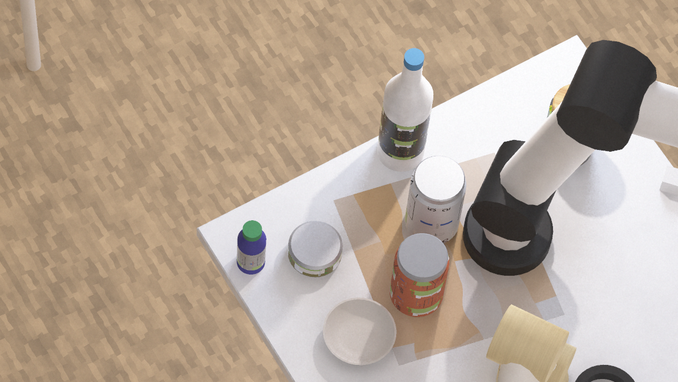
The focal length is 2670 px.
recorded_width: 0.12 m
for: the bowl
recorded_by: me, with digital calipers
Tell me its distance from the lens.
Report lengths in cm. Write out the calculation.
Real size ≈ 12.0 cm (as stated)
Edges: (323, 331), (395, 331)
Size in the image = 395 - 323 = 72 px
Distance from the camera = focal length × real size / size in the image = 2670 × 12.0 / 72 = 445.0 cm
